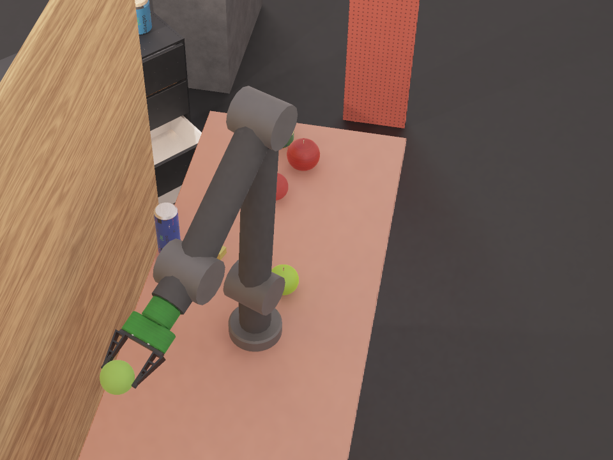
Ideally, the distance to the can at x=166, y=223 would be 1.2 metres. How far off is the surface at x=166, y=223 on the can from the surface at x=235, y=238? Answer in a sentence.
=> They're about 0.2 metres apart.
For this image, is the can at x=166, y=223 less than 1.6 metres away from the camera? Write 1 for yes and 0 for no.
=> 0
